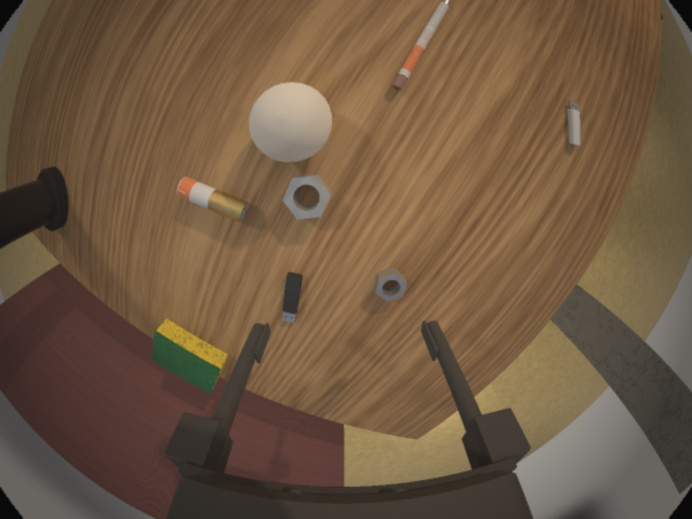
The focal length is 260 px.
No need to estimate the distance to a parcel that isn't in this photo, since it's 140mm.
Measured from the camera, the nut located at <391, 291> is 233mm away.
